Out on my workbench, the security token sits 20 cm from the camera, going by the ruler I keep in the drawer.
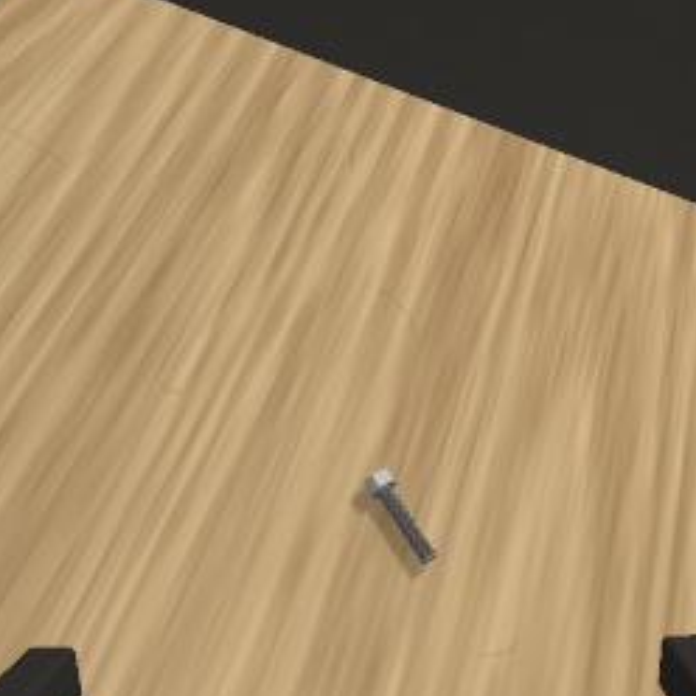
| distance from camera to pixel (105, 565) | 18.3 cm. |
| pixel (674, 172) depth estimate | 143.1 cm. |
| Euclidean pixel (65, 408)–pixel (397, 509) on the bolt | 9.6 cm. |
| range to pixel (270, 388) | 22.1 cm. |
